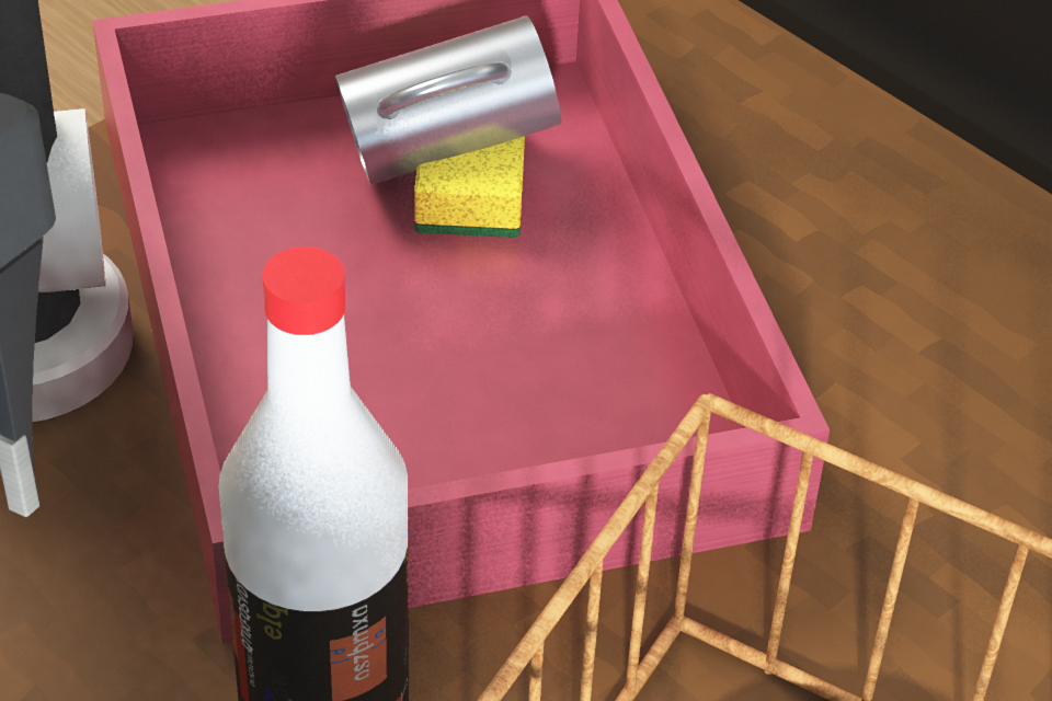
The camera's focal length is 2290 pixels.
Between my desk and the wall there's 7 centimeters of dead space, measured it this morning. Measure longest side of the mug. 11.5 centimeters.
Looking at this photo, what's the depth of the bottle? 89 centimeters.
